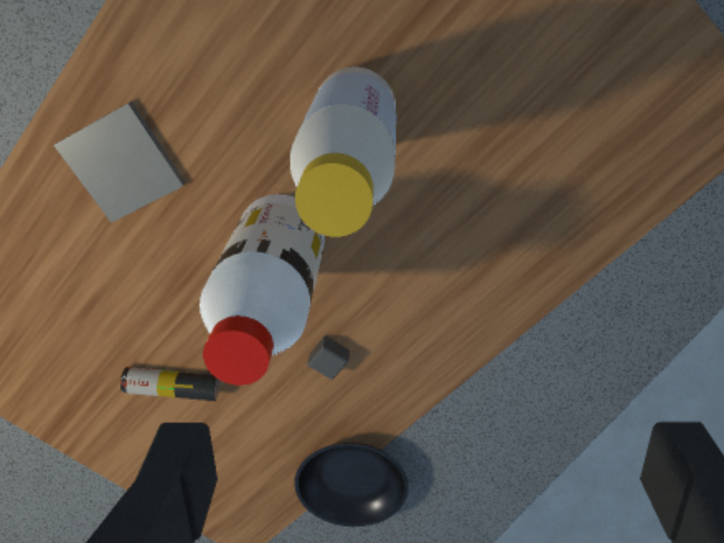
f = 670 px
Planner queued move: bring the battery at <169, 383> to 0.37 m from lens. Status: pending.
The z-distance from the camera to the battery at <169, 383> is 0.46 m.
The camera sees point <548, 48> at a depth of 0.37 m.
